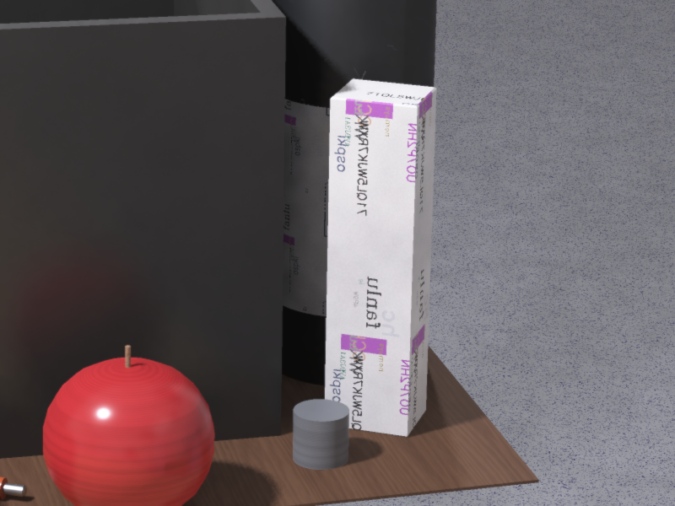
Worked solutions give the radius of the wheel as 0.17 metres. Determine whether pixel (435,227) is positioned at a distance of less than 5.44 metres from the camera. Yes
